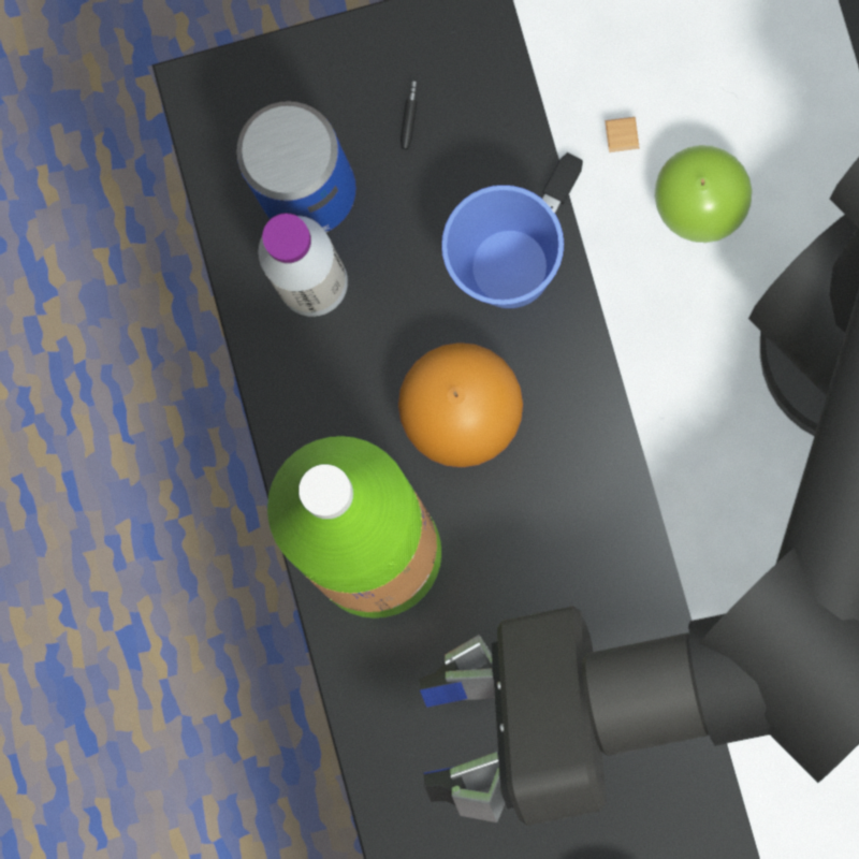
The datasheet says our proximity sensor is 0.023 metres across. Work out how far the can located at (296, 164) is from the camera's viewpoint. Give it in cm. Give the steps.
Actual size ≈ 6.4 cm
Opposite edges: (253, 190), (340, 147)
Size in the image = √((340 − 253)² + (190 − 147)²) = 97 px
Focal length ≈ 3570 px
Distance from the camera = focal length × actual size / size in the image = 3570 × 6.4 / 97 = 235.5 cm
